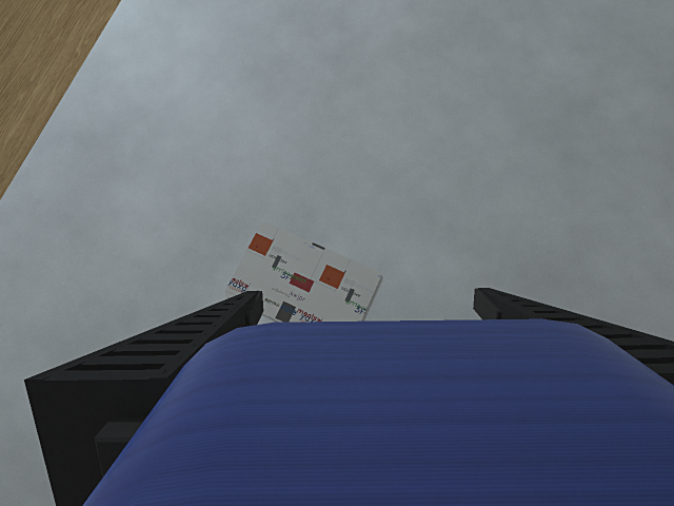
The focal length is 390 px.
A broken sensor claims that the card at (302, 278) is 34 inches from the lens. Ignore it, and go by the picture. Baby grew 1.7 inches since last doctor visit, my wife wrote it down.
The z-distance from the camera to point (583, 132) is 10 inches.
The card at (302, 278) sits 9.6 inches from the camera.
